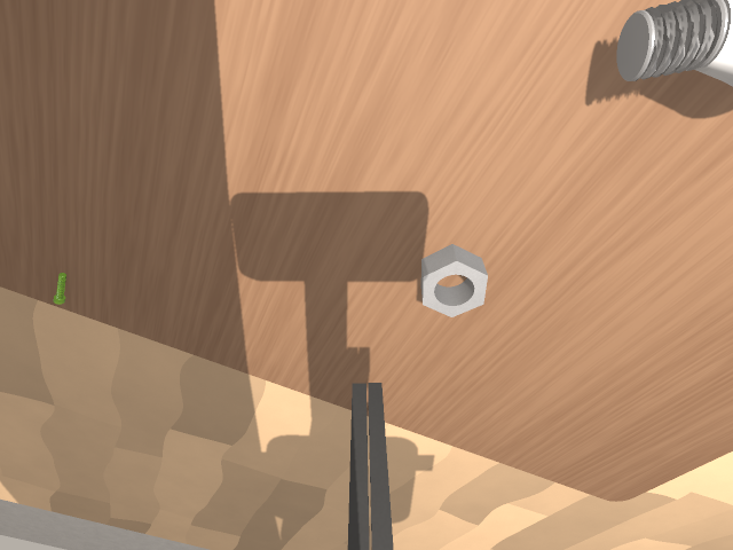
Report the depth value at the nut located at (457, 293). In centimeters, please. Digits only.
16.3
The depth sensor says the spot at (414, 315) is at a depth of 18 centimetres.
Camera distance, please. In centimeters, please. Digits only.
18
